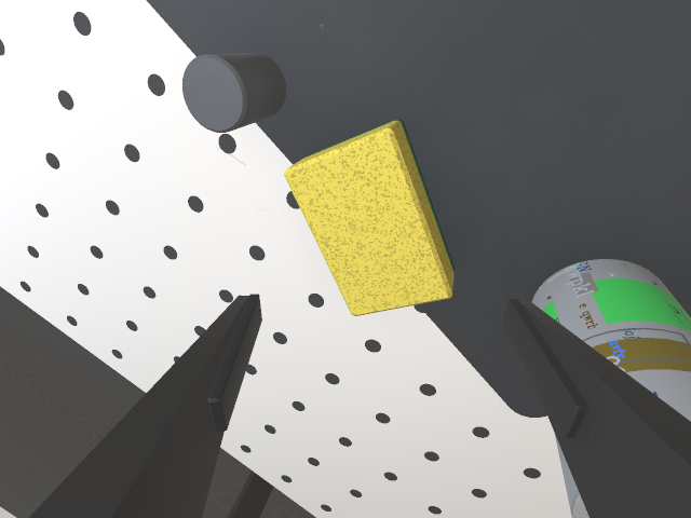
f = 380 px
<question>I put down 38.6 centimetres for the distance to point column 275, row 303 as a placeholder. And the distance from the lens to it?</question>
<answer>28.3 centimetres</answer>
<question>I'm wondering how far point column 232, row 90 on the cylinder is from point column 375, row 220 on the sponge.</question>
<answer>8.8 centimetres</answer>
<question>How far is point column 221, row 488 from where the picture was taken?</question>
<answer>181.7 centimetres</answer>
